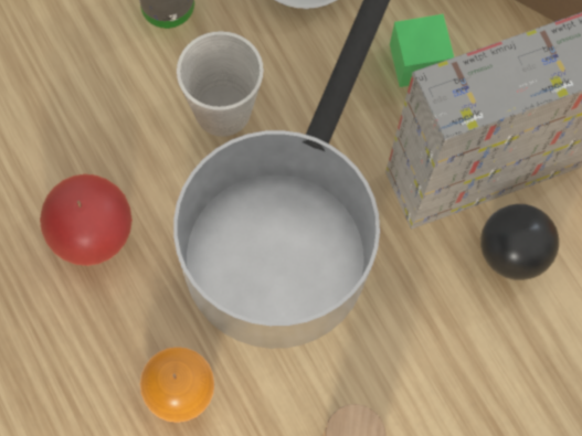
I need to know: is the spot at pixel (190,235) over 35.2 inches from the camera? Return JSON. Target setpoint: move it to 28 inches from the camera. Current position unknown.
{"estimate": true}
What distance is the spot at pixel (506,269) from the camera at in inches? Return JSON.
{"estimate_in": 41.1}
